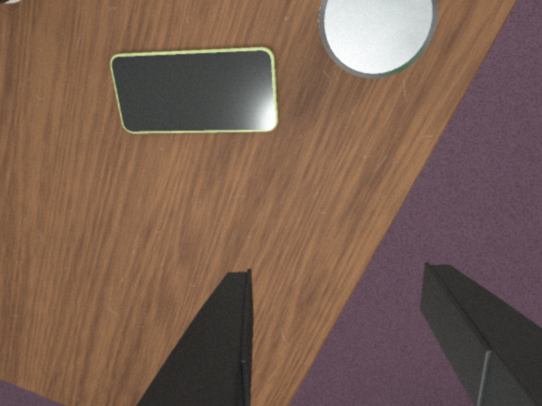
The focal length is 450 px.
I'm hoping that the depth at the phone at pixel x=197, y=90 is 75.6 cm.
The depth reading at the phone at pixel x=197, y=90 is 42.3 cm.
